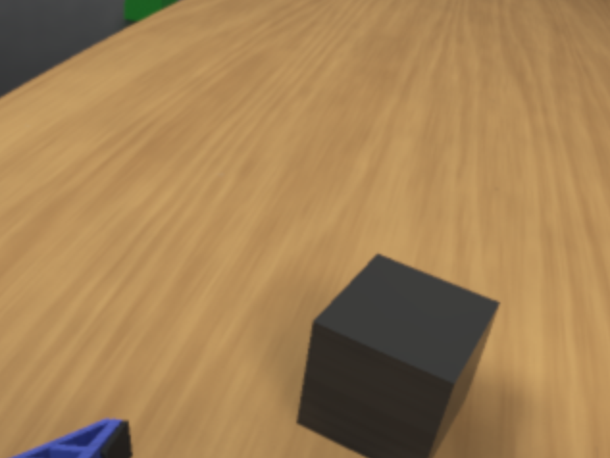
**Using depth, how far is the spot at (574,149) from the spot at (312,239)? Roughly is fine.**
19 cm

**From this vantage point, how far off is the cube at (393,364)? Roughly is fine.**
16 cm

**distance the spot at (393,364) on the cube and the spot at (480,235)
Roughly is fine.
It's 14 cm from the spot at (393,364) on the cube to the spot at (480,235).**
14 cm

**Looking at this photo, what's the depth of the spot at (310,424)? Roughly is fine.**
19 cm

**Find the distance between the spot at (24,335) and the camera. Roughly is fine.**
21 cm

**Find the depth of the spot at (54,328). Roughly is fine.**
21 cm

